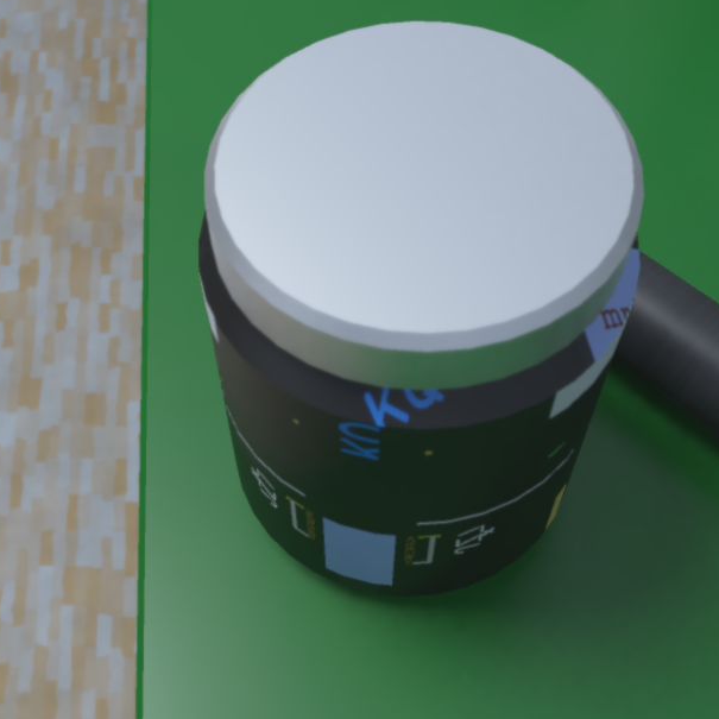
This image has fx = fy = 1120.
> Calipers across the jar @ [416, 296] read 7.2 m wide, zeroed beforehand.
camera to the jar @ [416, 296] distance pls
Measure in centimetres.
Approx. 17 cm.
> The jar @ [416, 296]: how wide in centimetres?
About 7.2 cm, going by the photo. Is 7.2 m a typo?
